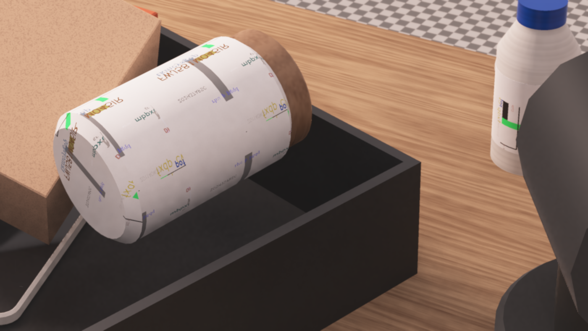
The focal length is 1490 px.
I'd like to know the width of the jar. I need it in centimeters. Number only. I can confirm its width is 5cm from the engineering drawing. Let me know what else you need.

5

